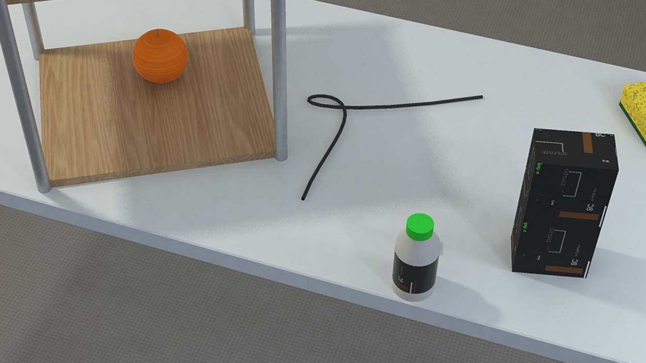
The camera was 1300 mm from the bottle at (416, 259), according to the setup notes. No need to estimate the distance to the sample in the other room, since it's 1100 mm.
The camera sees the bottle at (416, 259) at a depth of 1300 mm.
